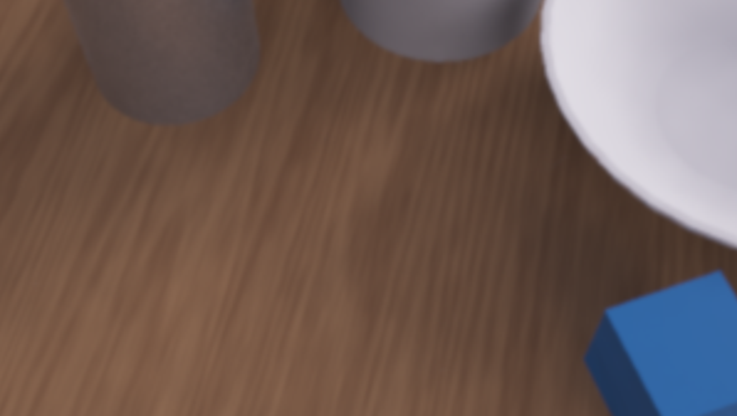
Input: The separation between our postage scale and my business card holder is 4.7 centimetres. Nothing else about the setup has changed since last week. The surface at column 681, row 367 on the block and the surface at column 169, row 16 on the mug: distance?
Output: 20.4 centimetres
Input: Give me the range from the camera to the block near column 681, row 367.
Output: 30.4 centimetres
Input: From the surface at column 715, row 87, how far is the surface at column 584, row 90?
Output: 6 centimetres
